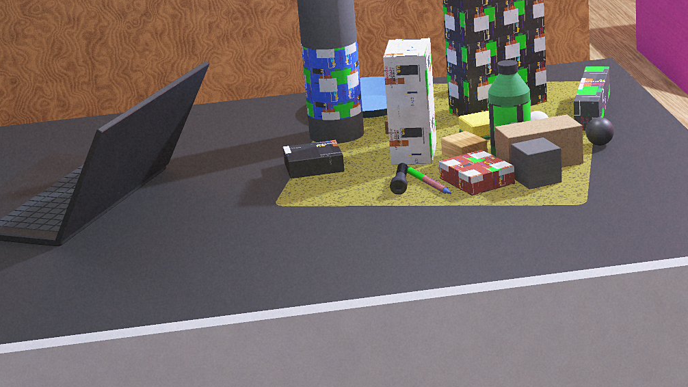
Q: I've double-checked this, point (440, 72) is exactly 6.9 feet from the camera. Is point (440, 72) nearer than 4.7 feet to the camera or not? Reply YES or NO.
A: NO
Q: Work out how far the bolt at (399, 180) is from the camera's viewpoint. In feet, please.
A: 5.2
